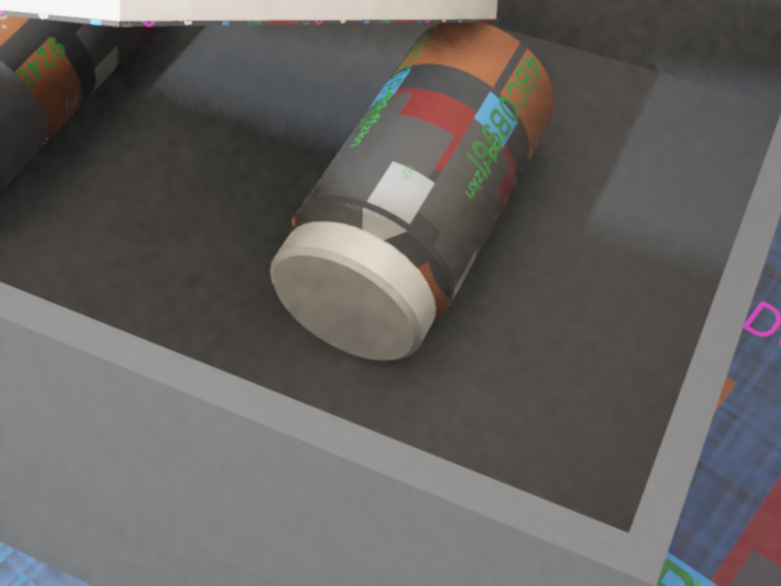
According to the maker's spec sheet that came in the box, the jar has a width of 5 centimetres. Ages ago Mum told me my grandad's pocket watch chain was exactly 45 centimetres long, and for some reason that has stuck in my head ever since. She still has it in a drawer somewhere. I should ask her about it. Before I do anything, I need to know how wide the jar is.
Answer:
5 centimetres
